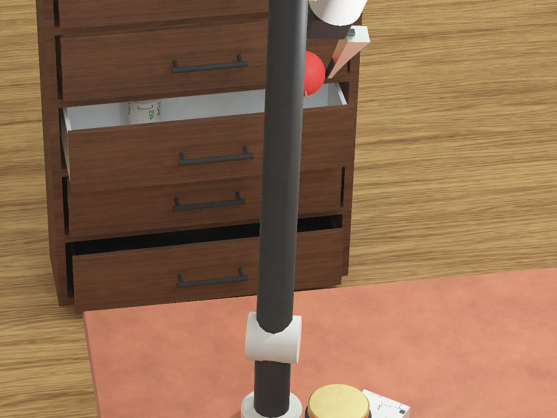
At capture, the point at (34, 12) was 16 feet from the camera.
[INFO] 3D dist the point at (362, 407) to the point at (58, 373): 4.4 feet
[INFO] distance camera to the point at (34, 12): 16 feet
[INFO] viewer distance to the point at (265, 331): 8.7 feet
